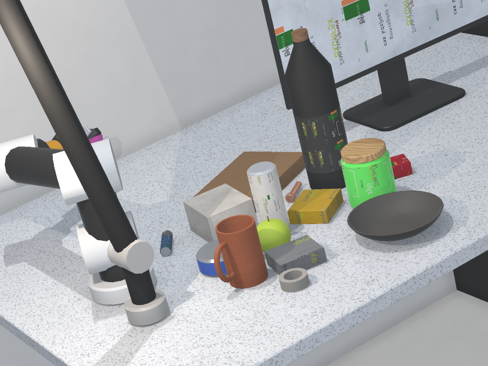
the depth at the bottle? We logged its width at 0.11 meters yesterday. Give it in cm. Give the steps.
True size = 11.0 cm (from the question)
Edges: (293, 114), (339, 104)
Apparent size = √((339 - 293)² + (114 - 104)²) = 47 px
Focal length ≈ 1320 px
Distance = focal length · true size / apparent size = 1320 · 11.0 / 47 = 308.9 cm
